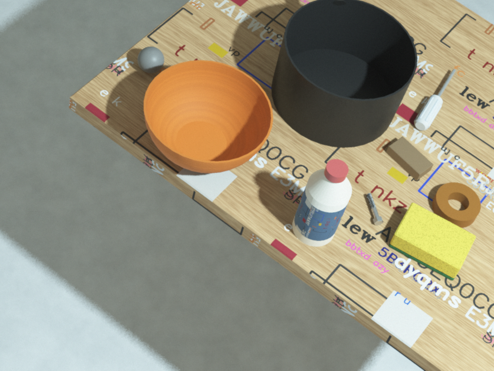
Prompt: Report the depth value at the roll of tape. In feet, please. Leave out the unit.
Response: 5.6

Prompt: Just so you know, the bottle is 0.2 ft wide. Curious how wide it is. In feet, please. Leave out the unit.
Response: 0.2

